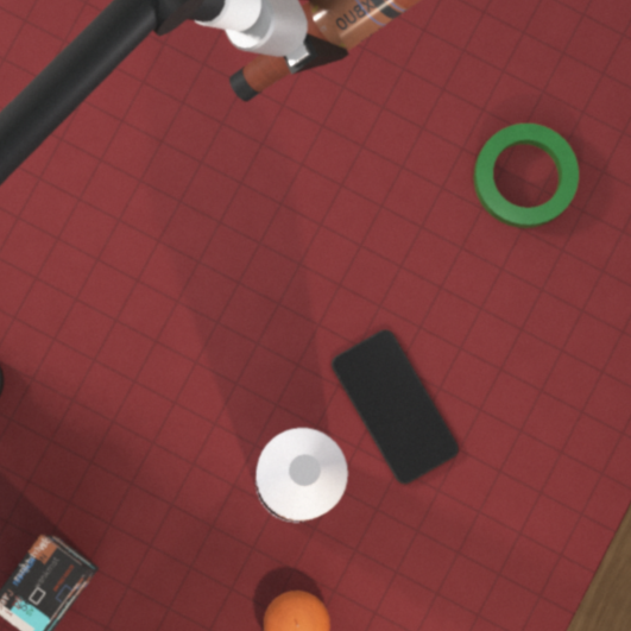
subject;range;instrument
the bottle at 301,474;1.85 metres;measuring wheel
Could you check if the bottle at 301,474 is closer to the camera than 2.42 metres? Yep.
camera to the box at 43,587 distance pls ~1.97 metres.
